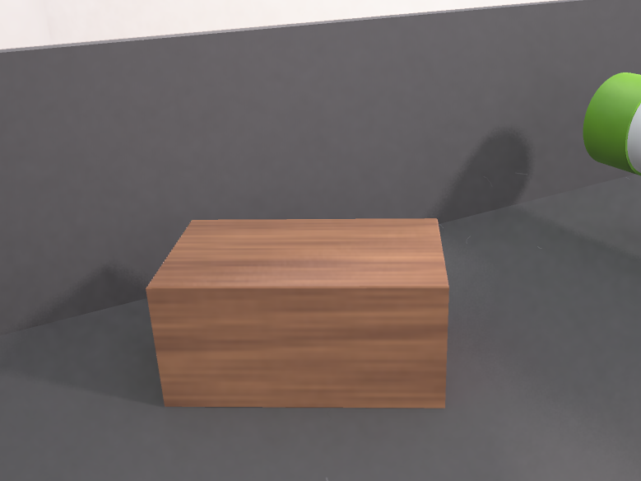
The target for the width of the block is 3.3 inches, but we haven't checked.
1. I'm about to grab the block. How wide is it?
2.4 inches
